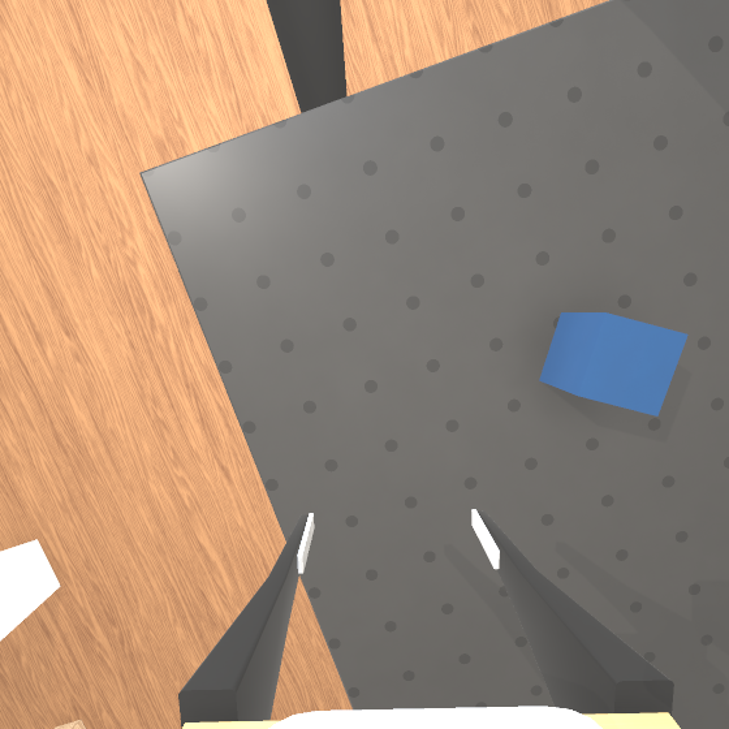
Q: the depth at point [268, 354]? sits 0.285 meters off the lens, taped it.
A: 0.285 meters
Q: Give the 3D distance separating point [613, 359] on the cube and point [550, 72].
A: 0.197 meters
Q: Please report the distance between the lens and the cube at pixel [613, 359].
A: 0.234 meters
